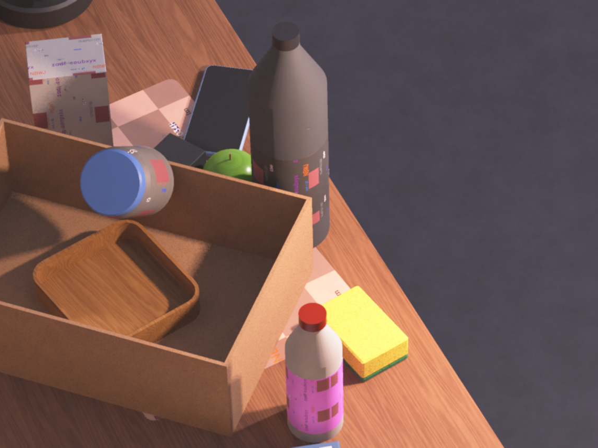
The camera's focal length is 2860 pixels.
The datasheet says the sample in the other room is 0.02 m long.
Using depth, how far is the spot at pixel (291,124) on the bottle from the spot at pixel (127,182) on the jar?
0.19 m
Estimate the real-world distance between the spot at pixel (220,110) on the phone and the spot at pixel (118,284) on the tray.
0.3 m
